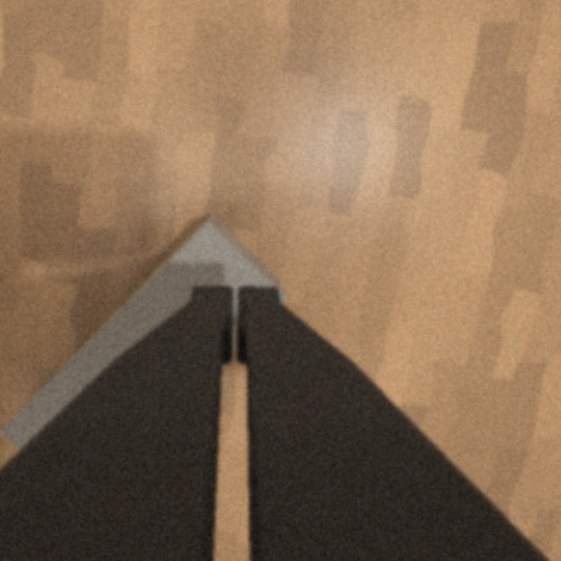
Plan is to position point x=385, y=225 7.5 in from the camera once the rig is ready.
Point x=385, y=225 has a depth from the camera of 6.1 in.
